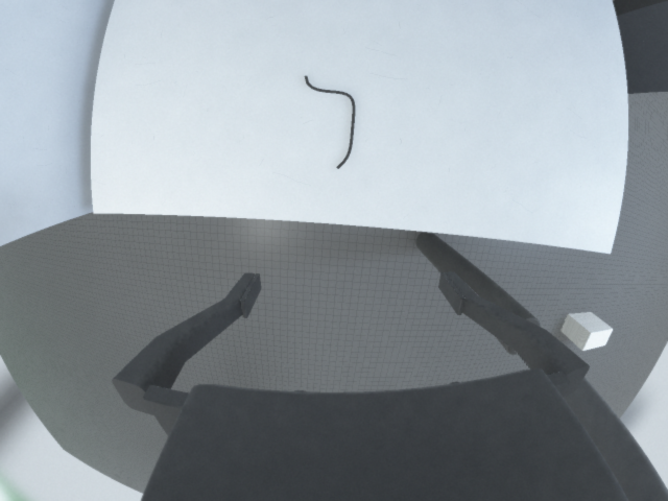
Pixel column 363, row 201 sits 380 mm from the camera.
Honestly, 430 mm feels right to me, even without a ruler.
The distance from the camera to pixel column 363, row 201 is 380 mm.
